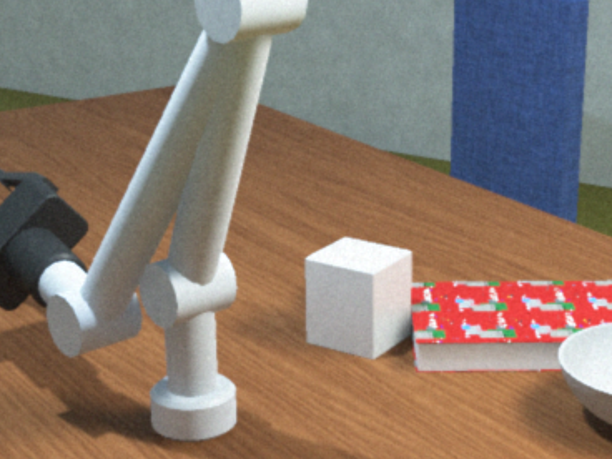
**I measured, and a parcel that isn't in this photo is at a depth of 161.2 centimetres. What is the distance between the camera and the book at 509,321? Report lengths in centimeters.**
129.6 centimetres

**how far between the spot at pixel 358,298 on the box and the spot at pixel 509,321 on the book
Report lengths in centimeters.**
14.3 centimetres

